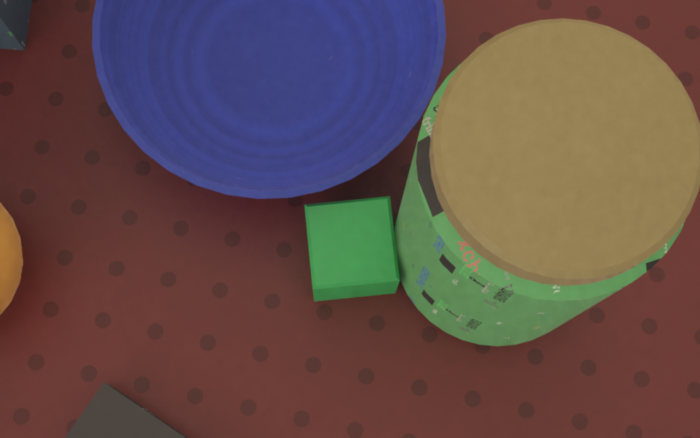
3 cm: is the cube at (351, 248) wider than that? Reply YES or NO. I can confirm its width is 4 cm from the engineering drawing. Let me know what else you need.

YES

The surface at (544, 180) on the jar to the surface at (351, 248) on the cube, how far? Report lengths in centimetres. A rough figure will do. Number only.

15

